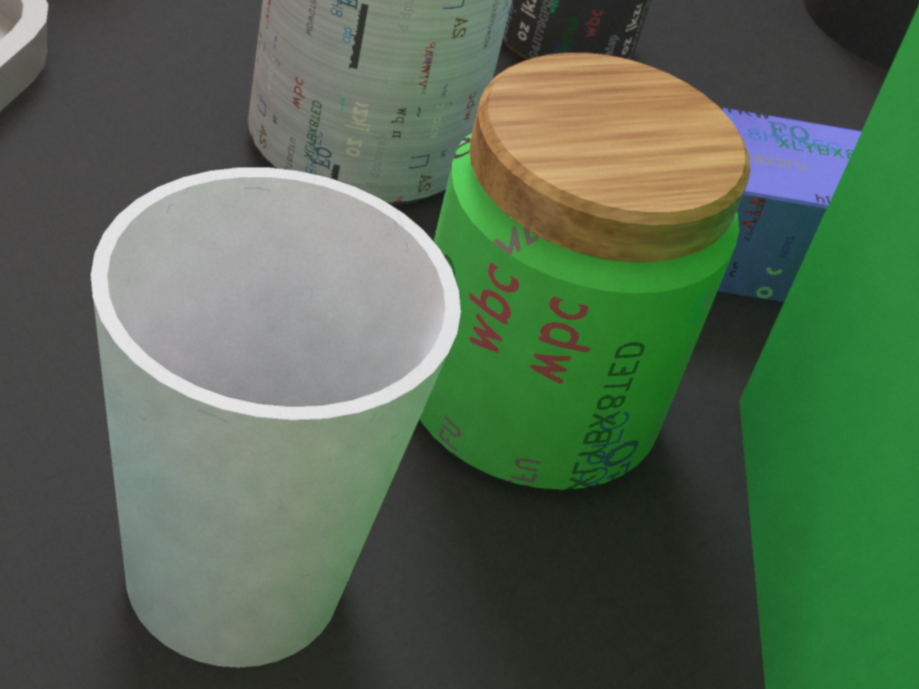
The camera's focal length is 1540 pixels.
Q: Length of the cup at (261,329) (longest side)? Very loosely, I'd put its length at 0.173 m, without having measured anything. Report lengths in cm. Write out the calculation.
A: Distance ≈ 34.0 cm
Endpoints: (261, 168), (315, 637)
Size in pixels = √((315 - 261)² + (637 - 168)²) = 472 px
True size = distance · size in pixels / focal length = 34.0 · 472 / 1540 = 10.4 cm
